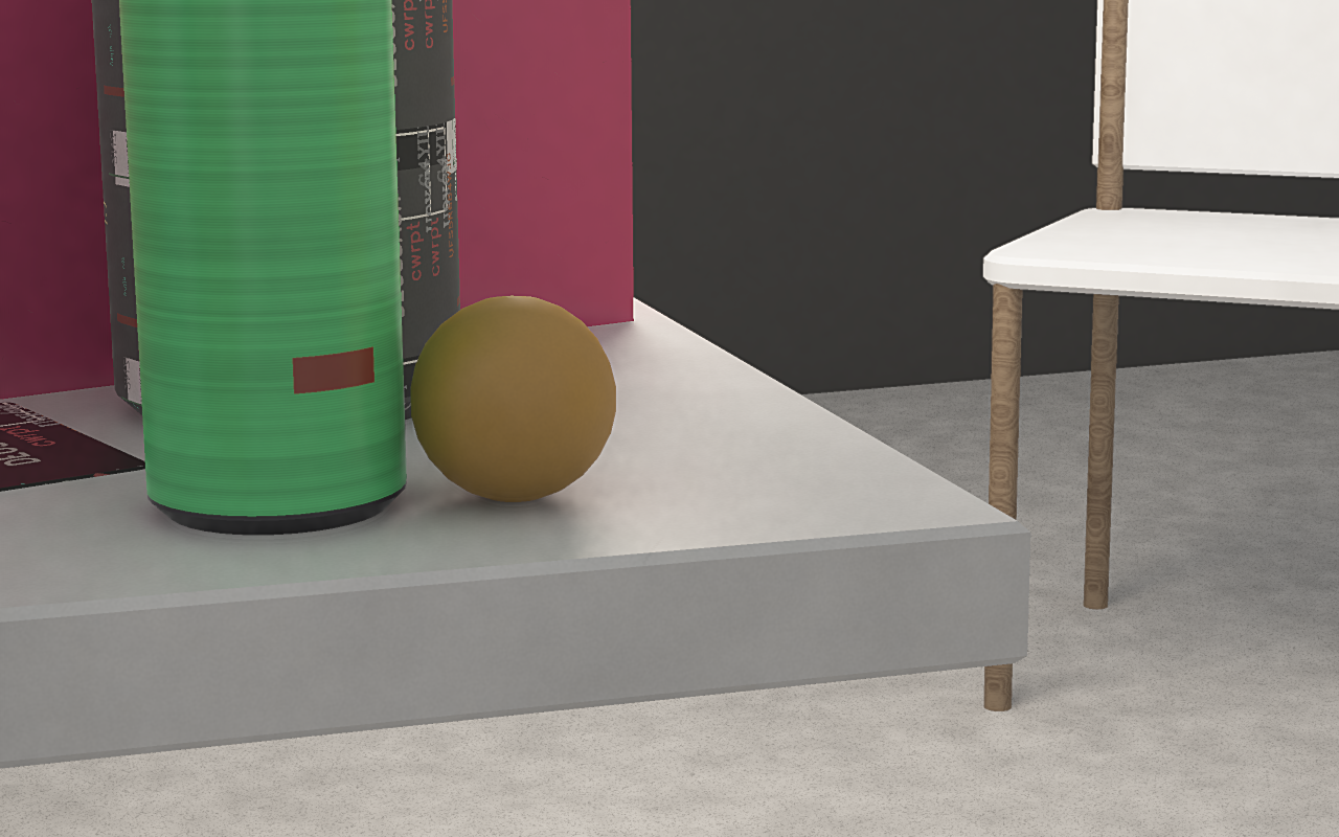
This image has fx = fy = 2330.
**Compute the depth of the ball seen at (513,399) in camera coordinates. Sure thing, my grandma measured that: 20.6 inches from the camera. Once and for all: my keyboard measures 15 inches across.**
The depth is 20.6 inches.

